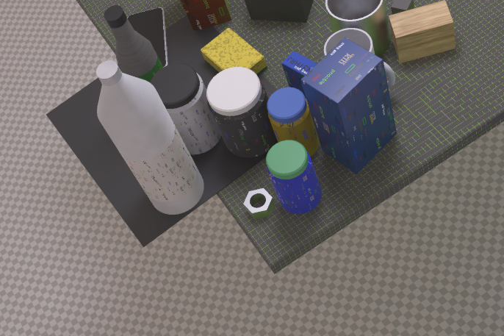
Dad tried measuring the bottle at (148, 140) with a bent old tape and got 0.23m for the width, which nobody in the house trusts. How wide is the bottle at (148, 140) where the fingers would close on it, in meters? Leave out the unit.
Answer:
0.09
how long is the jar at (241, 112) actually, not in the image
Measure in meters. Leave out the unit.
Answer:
0.14
